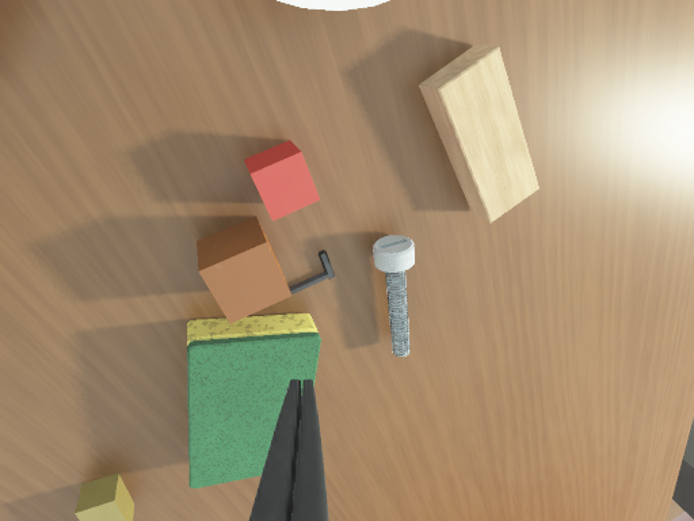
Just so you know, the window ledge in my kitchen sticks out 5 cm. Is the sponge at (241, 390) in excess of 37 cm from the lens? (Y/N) N
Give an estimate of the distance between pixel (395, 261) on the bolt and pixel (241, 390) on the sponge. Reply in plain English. Around 11 cm, point to point.
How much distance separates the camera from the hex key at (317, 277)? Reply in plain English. 23 cm from the camera.
